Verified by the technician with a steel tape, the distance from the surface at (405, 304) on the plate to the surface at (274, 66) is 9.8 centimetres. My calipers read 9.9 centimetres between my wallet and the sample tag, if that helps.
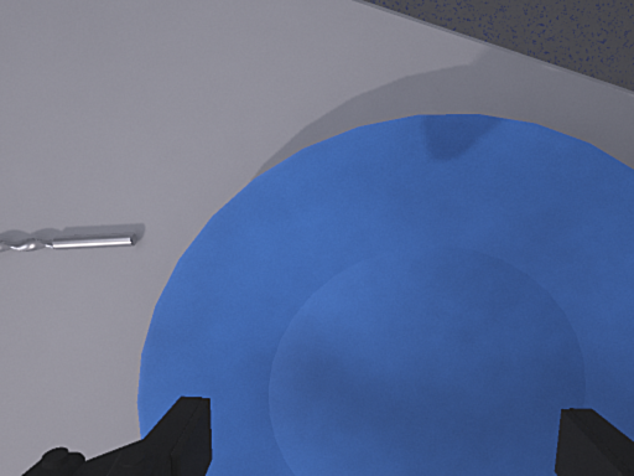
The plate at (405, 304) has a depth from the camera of 16.4 centimetres.
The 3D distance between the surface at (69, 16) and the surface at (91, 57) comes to 1.4 centimetres.
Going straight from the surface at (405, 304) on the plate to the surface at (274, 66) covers 9.8 centimetres.
